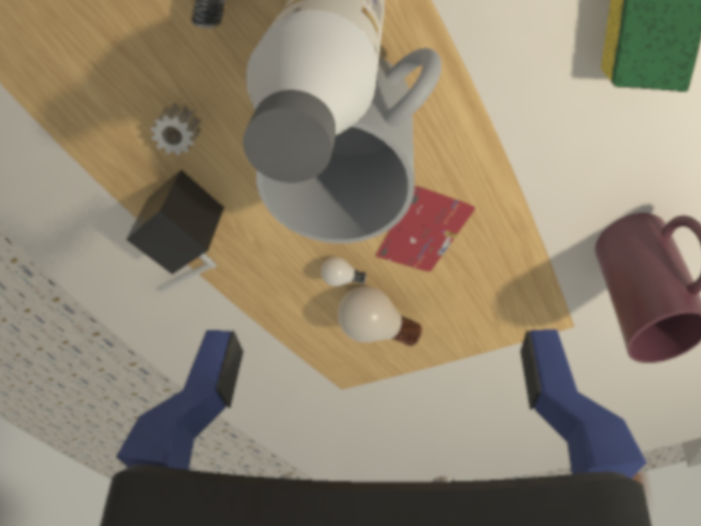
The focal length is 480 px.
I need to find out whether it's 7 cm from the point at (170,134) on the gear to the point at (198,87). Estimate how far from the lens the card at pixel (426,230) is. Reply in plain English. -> Measured from the camera, the card at pixel (426,230) is 39.4 cm away.
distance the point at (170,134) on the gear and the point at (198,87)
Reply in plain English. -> The 3D distance between the point at (170,134) on the gear and the point at (198,87) comes to 4.3 cm.
